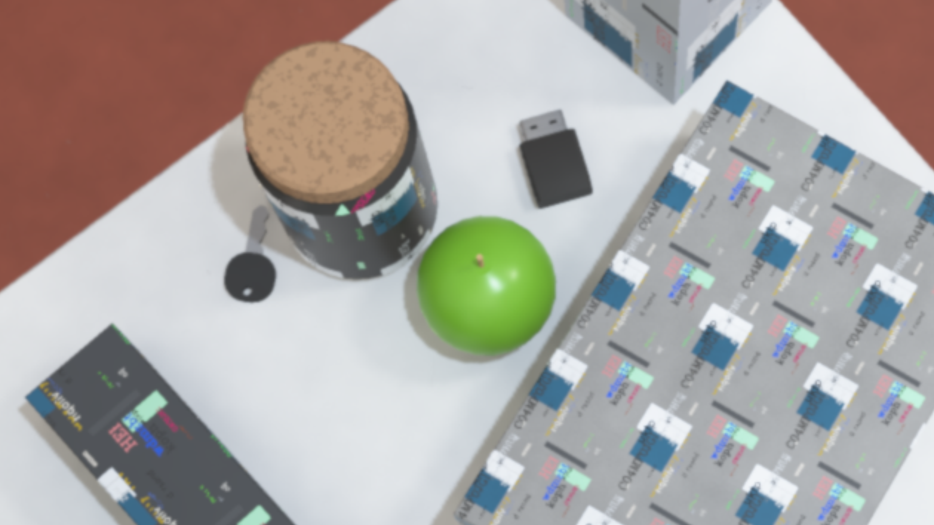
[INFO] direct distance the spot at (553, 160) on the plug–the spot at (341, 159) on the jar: 13.3 cm
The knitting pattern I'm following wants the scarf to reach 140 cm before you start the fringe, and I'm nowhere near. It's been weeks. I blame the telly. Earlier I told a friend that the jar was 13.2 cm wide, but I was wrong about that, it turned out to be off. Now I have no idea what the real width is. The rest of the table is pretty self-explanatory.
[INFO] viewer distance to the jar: 71.4 cm
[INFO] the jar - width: 6.9 cm
